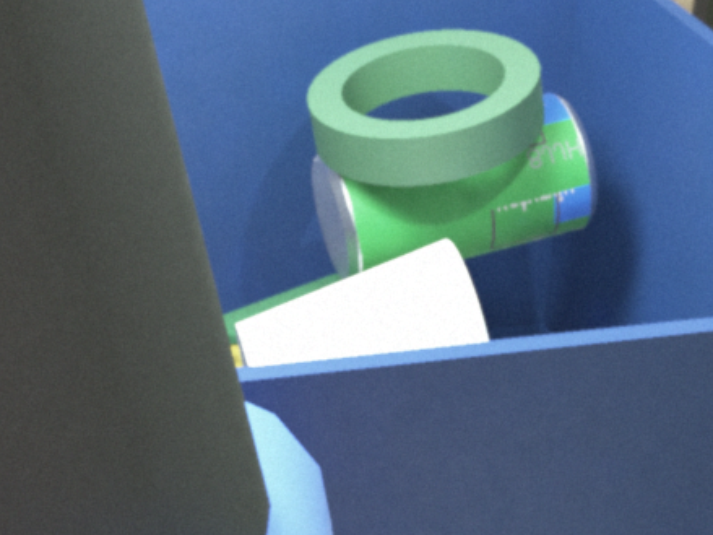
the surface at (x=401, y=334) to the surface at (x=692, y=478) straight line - 0.12 m.
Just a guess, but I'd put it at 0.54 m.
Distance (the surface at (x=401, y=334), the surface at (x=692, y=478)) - 0.12 m.
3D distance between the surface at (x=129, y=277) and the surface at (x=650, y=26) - 0.54 m.
